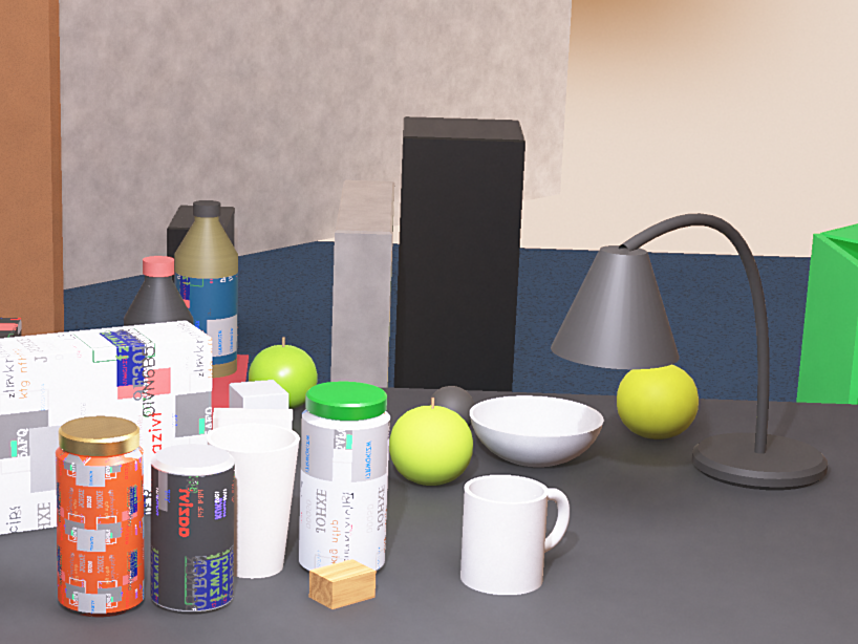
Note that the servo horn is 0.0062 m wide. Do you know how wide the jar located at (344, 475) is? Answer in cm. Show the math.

Depth ≈ 162.9 cm
Opposite edges: (301, 476), (387, 477)
Span in pixels = √((387 - 301)² + (477 - 476)²) = 86 px
Focal length ≈ 2000 px
True span = depth · span in pixels / focal length = 162.9 · 86 / 2000 = 7.0 cm
